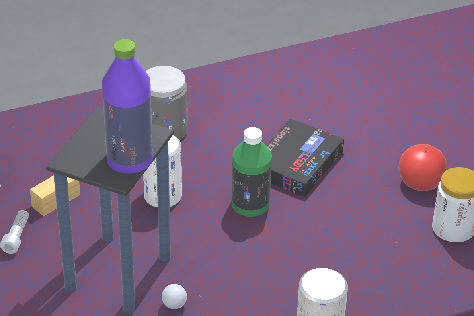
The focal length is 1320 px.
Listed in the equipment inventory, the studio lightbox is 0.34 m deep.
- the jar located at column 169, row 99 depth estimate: 2.34 m
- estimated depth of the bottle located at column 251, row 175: 2.2 m
